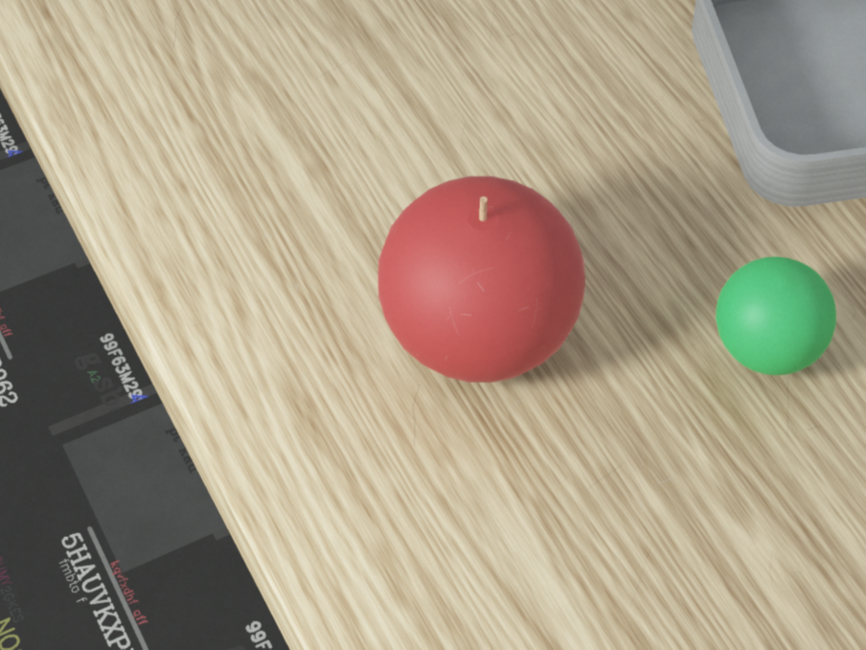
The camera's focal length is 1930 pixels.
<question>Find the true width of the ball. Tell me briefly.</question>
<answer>Something like 4.2 centimeters.</answer>
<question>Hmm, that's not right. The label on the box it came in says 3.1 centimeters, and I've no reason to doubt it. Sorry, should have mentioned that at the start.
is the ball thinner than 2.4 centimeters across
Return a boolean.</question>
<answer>False</answer>
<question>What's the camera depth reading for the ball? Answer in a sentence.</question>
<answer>The depth is 50.1 centimeters.</answer>
